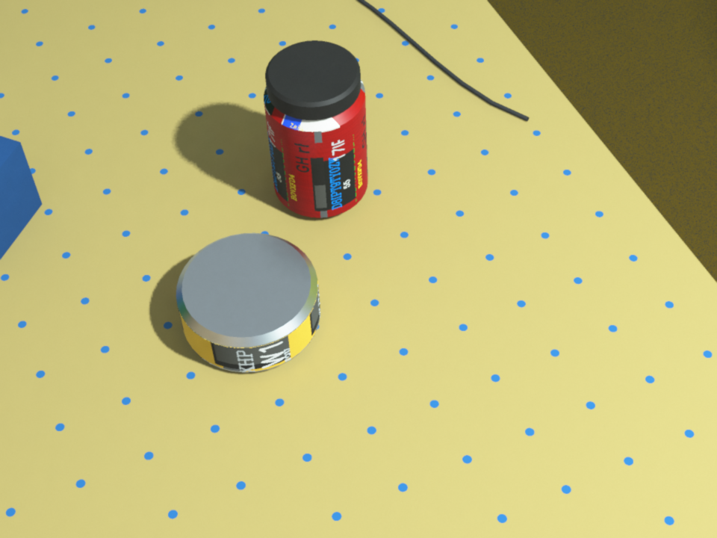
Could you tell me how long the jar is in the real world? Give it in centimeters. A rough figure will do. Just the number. 11
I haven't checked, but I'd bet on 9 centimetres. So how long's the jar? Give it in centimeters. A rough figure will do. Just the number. 11
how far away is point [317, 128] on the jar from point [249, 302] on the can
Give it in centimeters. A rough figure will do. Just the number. 11
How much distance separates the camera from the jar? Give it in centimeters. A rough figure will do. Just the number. 74
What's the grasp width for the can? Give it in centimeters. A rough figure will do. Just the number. 8
